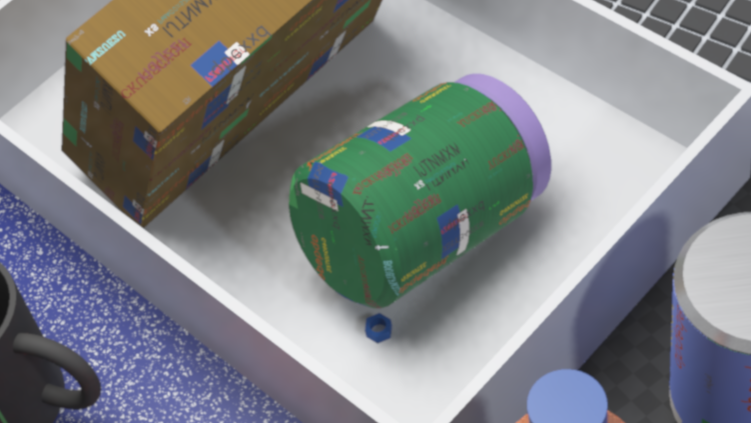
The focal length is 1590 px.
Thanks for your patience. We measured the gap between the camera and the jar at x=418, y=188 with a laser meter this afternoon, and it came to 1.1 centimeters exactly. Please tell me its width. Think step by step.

1.1 centimeters can't be right, so I'll go by the picture.
Depth ≈ 79.6 cm
Opposite edges: (377, 120), (465, 252)
Size in pixels = √((465 - 377)² + (252 - 120)²) = 159 px
True size = depth · size in pixels / focal length = 79.6 · 159 / 1590 = 8.0 cm
